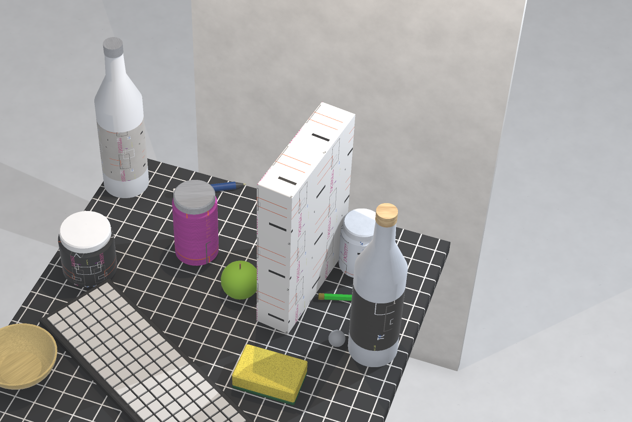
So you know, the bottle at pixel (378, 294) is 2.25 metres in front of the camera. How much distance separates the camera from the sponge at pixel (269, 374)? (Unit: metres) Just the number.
2.33
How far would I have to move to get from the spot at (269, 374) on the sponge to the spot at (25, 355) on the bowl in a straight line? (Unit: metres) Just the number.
0.45
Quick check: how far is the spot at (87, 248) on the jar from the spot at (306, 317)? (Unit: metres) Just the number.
0.43
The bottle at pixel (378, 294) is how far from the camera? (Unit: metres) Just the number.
2.25
